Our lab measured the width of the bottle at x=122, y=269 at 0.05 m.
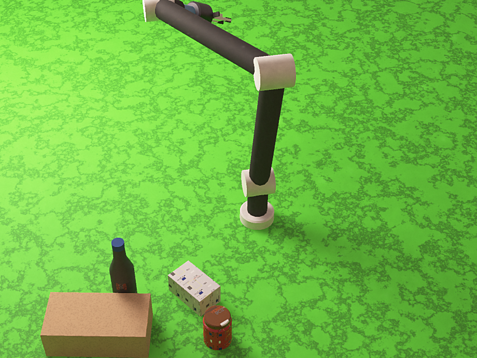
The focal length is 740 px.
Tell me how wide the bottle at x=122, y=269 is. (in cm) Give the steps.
True span = 5.0 cm (as stated)
There's nothing to calculate: the width is 5.0 cm.
